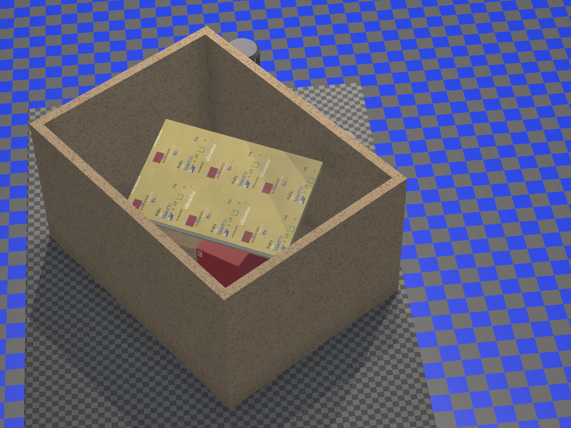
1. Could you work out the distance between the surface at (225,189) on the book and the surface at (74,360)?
~0.3 meters.
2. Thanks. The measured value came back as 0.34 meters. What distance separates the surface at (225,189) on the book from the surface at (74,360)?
0.34 meters.
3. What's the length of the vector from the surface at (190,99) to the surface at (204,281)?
~0.5 meters.
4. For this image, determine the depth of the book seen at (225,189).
~2.13 meters.
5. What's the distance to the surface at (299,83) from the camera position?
~4.03 meters.
